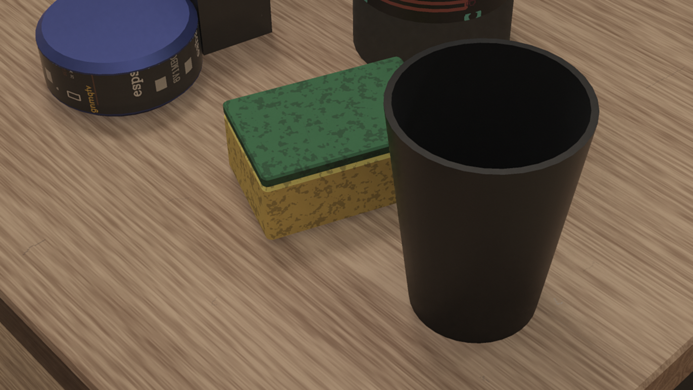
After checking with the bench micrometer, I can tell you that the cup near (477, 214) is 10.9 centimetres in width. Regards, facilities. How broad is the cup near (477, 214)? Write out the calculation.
Actual span ≈ 10.9 cm (from the question)
Answer: 10.9 cm
